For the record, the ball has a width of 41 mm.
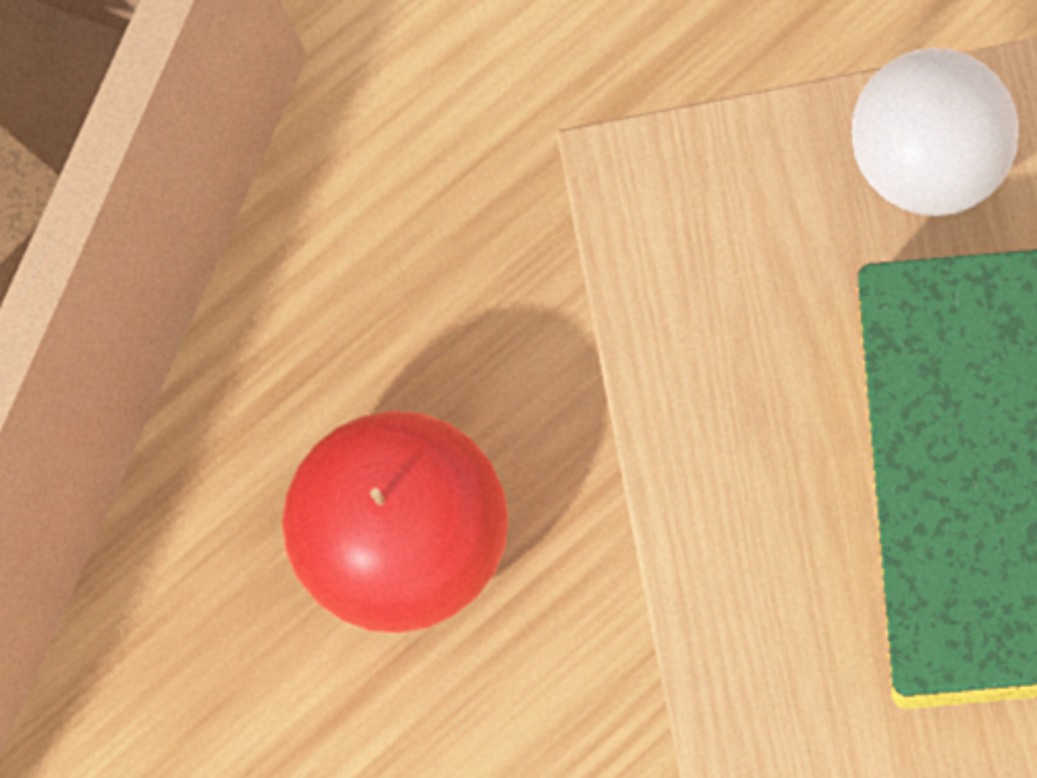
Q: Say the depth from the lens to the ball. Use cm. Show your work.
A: True size = 4.1 cm, as given
Opposite edges: (853, 131), (1017, 131)
Apparent size = 1017 - 853 = 164 px
Focal length ≈ 3510 px
Distance from the camera = focal length × true size / apparent size = 3510 × 4.1 / 164 = 87.7 cm
